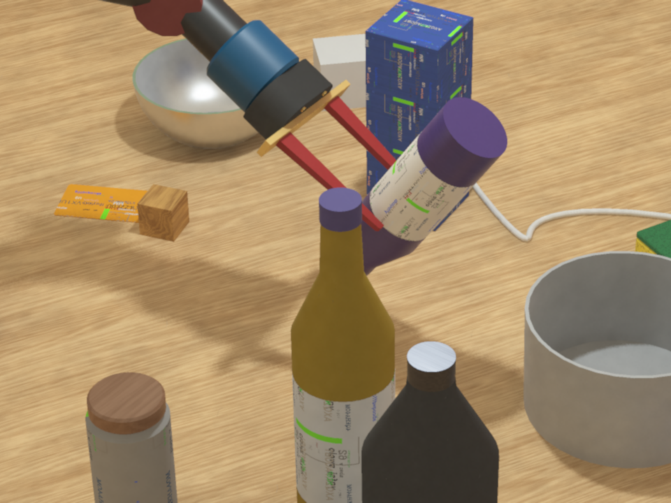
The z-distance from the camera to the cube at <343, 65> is 2m.
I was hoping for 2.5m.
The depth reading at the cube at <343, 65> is 2m.
